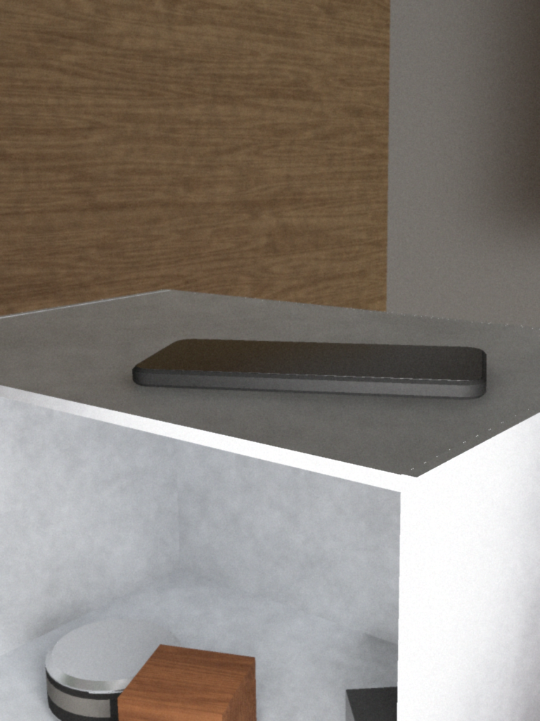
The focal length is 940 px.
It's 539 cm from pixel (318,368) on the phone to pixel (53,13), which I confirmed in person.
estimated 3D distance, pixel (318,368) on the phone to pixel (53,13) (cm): 539
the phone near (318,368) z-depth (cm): 58.1
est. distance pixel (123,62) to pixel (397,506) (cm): 541.3
